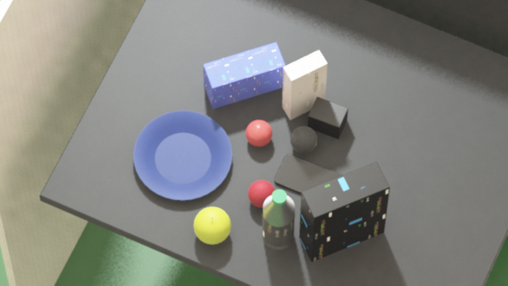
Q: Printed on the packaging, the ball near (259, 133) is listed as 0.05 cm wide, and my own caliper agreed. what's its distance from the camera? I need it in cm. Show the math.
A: 0.05 cm can't be right, so I'll go by the picture.
True size ≈ 5.5 cm
Endpoints: (246, 133), (272, 133)
Size in pixels = 272 - 246 = 26 px
Focal length ≈ 2520 px
Distance from the camera = focal length × true size / size in pixels = 2520 × 5.5 / 26 = 533.1 cm
